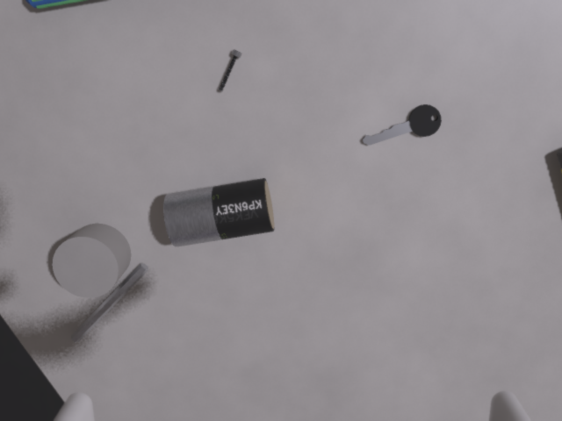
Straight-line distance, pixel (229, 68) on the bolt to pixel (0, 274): 20.6 centimeters.
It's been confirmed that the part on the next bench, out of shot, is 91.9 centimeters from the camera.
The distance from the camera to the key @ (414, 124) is 33.1 centimeters.
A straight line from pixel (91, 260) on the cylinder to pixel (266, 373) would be 14.2 centimeters long.
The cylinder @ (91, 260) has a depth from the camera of 33.8 centimeters.
